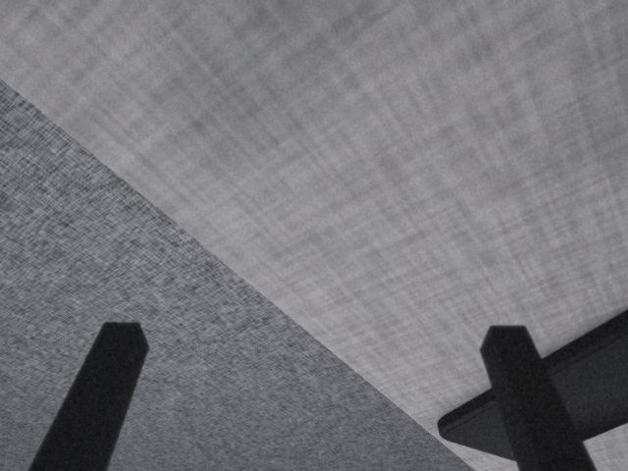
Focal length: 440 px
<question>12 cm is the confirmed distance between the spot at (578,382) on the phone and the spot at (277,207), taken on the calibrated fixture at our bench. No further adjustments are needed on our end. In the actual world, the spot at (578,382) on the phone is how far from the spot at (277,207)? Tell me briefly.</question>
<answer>It comes to 12 cm.</answer>
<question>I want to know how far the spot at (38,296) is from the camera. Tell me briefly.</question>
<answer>The depth is 93.6 cm.</answer>
